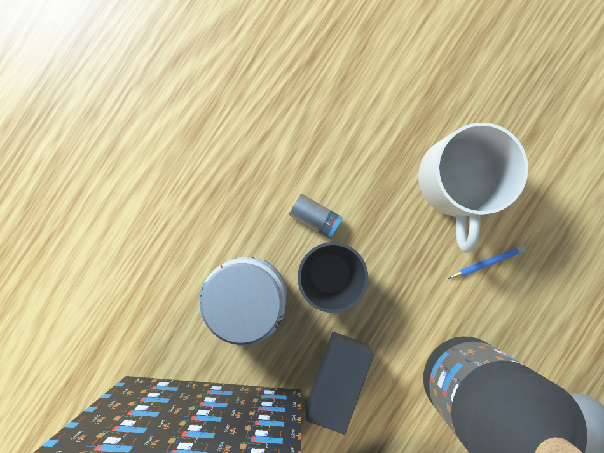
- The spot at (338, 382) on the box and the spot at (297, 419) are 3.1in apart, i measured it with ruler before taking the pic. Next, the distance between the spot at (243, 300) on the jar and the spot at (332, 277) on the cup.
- Straight line: 5.2in.
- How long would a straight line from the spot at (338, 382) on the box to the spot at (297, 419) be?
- It comes to 3.1in.
